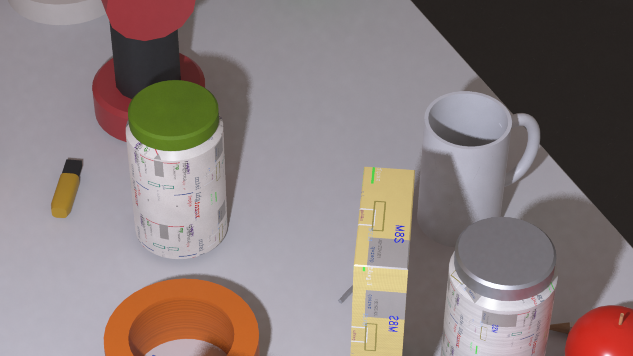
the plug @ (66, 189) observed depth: 1318 millimeters
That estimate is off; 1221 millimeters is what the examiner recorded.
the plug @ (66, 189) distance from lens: 1221 millimeters
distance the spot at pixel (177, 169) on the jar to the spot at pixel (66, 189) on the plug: 139 millimeters
